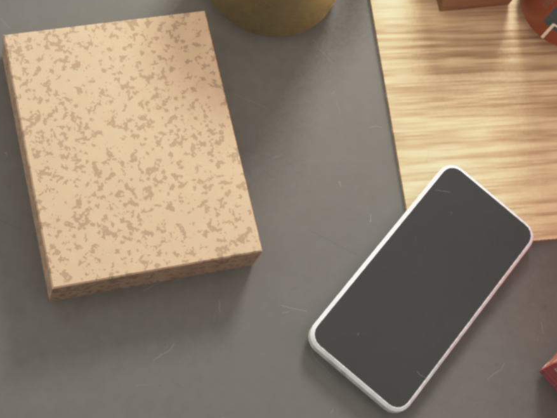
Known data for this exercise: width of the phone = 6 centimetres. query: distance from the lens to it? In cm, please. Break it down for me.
Actual size ≈ 6.0 cm (from the question)
Edge pixels: (375, 250), (468, 326)
Size in pixels = √((468 - 375)² + (326 - 250)²) = 120 px
Focal length ≈ 1370 px
Depth = focal length × actual size / size in pixels = 1370 × 6.0 / 120 = 68.5 cm
